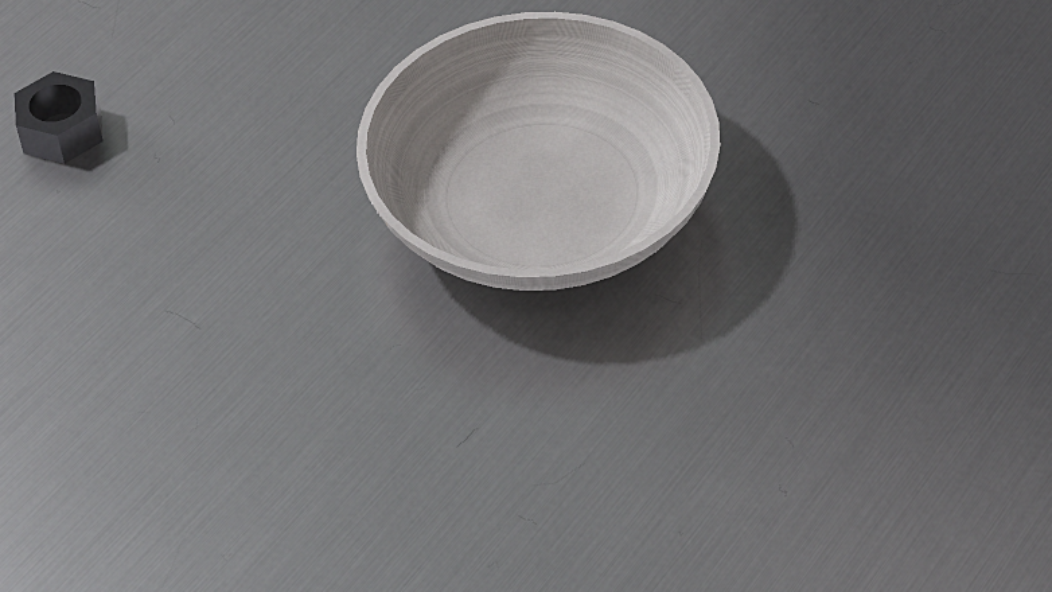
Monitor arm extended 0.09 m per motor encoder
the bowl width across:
0.112 m.
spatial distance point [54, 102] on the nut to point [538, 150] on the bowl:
0.161 m.
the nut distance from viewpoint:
0.841 m.
